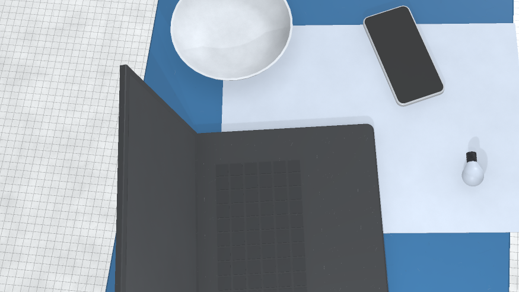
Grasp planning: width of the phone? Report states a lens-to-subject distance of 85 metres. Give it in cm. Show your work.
85 metres can't be right, so I'll go by the picture.
Distance ≈ 131.6 cm
Opposite edges: (380, 65), (426, 46)
Size in the image = √((426 - 380)² + (65 - 46)²) = 50 px
Focal length ≈ 950 px
Real size = distance × size in the image / focal length = 131.6 × 50 / 950 = 6.9 cm
